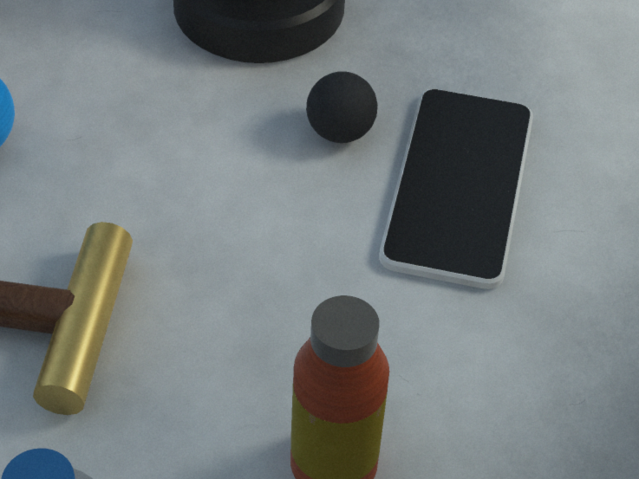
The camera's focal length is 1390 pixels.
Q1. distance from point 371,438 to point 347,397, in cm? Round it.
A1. 4

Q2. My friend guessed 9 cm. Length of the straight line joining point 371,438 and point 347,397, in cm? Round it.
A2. 4

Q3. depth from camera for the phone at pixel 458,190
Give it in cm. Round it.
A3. 82

